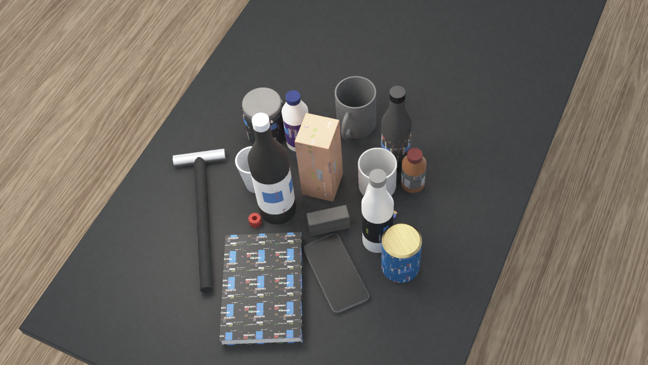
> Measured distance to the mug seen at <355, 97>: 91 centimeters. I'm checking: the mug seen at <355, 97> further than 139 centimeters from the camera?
Nope
